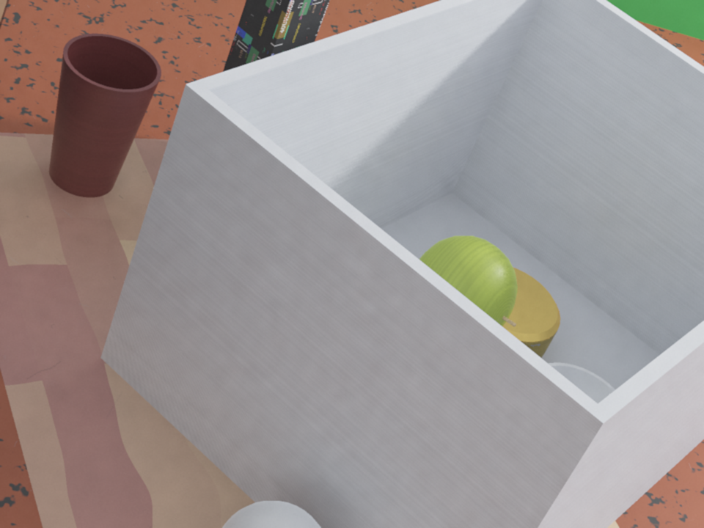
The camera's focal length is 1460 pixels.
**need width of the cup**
6cm

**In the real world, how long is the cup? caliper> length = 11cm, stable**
11cm

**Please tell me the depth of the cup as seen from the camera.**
94.6cm

